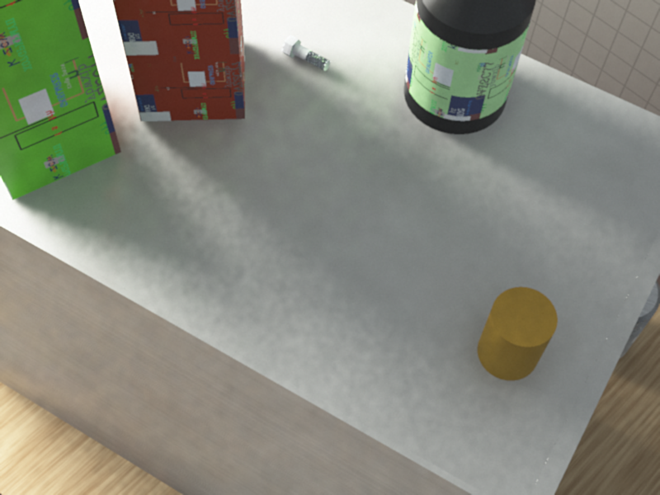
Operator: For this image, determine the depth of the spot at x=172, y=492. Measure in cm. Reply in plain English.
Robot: The range from the camera to the spot at x=172, y=492 is 98 cm.
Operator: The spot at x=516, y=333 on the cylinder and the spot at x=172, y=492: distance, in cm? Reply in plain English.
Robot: The distance from the spot at x=516, y=333 on the cylinder to the spot at x=172, y=492 is 56.8 cm.
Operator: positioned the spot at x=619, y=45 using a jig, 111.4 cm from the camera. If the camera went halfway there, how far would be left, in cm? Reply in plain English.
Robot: That would be 55.7 cm.
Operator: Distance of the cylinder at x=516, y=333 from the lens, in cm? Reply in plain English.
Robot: In camera coordinates, the cylinder at x=516, y=333 has a depth of 48.3 cm.
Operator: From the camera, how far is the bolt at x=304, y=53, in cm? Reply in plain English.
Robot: The range from the camera to the bolt at x=304, y=53 is 61.3 cm.
